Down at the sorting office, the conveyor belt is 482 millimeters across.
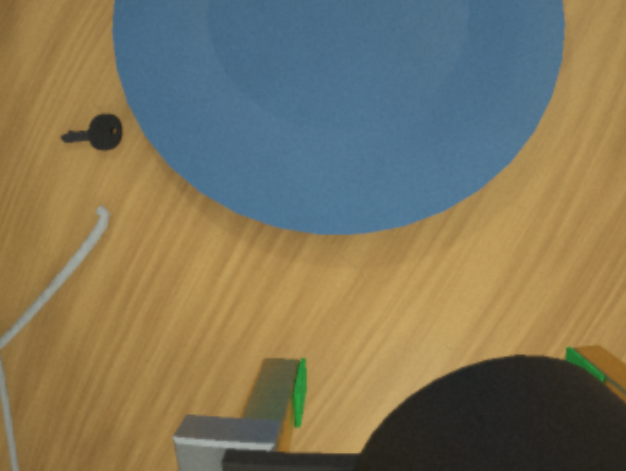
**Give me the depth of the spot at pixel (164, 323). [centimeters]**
It's about 25.1cm away.

